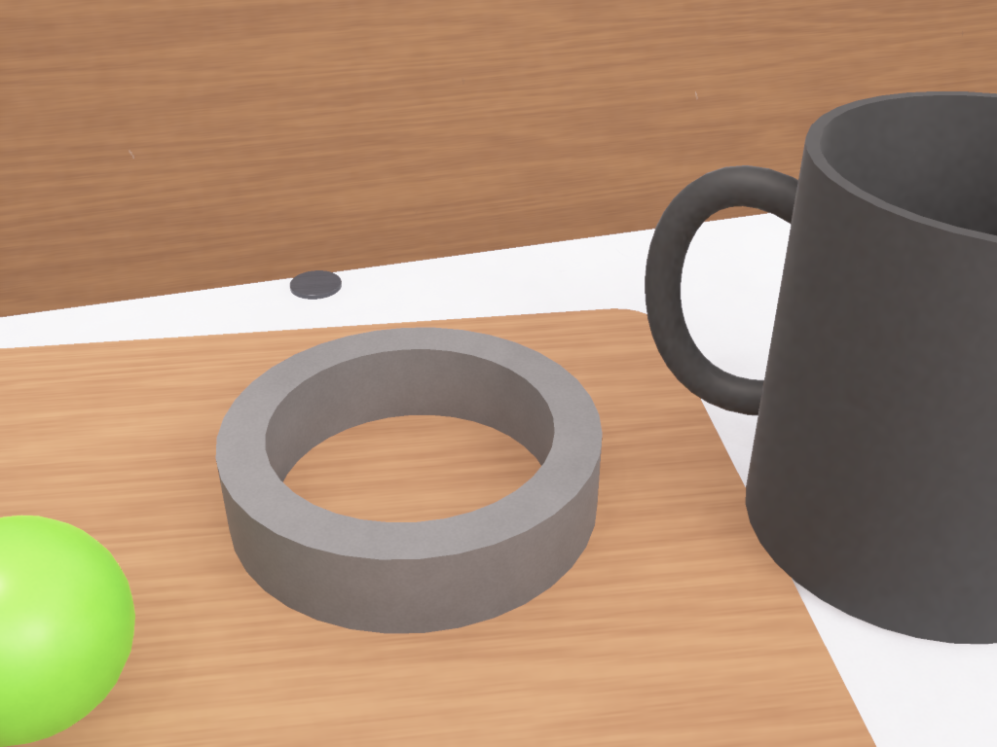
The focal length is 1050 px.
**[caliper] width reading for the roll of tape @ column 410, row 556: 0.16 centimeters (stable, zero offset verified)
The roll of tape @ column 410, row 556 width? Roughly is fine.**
I think there's been a mix-up: it looks like 9 centimeters, not 0.16 centimeters.

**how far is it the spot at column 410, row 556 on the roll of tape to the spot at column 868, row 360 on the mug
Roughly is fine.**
~11 centimeters

